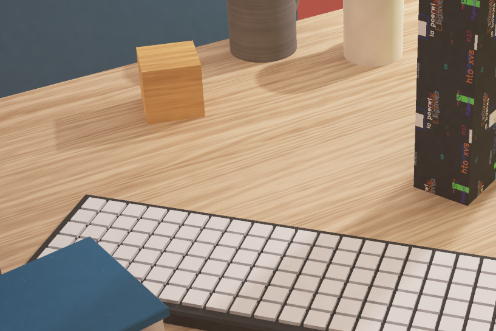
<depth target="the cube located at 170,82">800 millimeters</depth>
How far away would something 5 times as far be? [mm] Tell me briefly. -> It works out to 4000 millimeters.
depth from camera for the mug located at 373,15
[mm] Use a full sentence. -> In camera coordinates, the mug located at 373,15 has a depth of 866 millimeters.
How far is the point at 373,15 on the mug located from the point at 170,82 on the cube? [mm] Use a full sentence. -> The Euclidean distance from the point at 373,15 on the mug to the point at 170,82 on the cube measures 179 millimeters.
